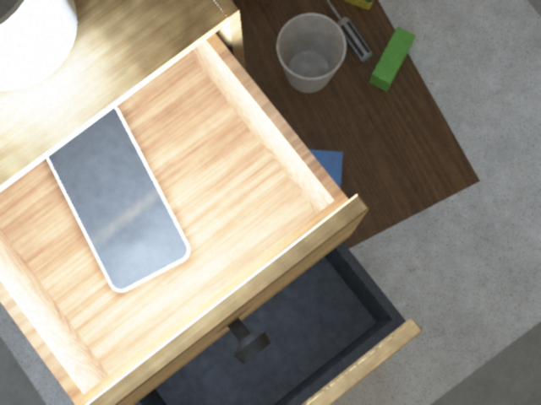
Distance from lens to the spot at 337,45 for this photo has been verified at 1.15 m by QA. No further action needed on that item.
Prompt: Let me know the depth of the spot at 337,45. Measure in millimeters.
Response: 1150 mm.

